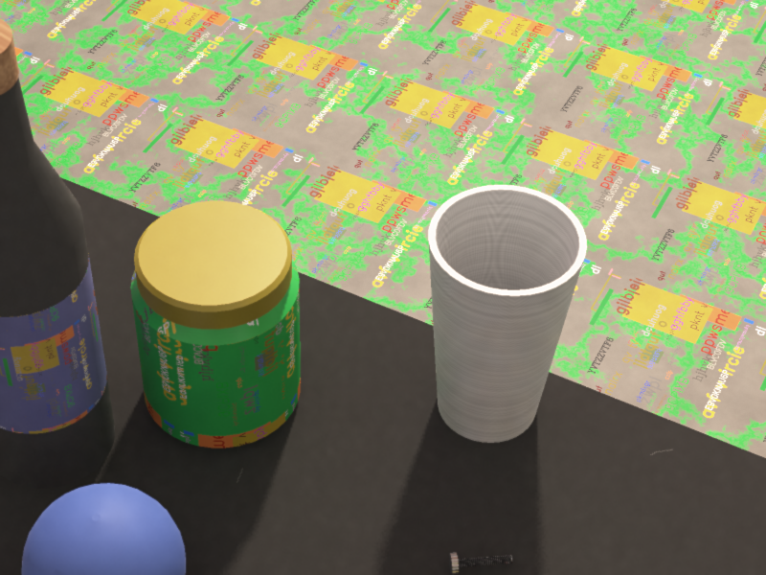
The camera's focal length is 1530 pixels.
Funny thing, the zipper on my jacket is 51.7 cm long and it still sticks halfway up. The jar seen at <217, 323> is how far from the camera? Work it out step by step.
Actual span ≈ 7.3 cm
Edges: (135, 325), (298, 323)
Span in pixels = √((298 - 135)² + (325 - 323)²) = 163 px
Distance from the camera = focal length · actual span / span in pixels = 1530 · 7.3 / 163 = 68.5 cm
